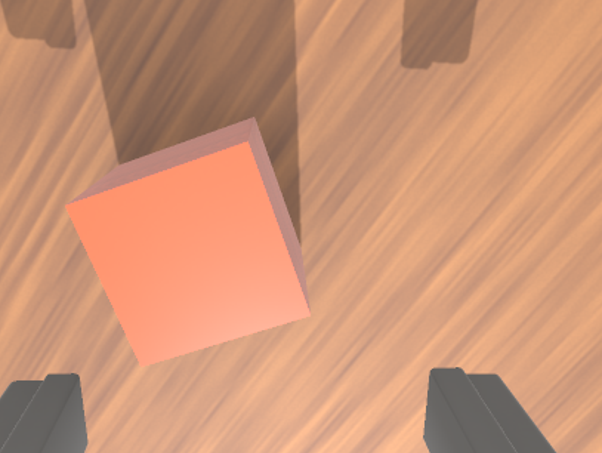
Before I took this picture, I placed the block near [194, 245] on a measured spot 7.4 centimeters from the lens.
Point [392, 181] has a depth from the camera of 10.1 centimeters.
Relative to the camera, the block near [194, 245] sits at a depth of 7.4 centimeters.
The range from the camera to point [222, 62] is 9.2 centimeters.
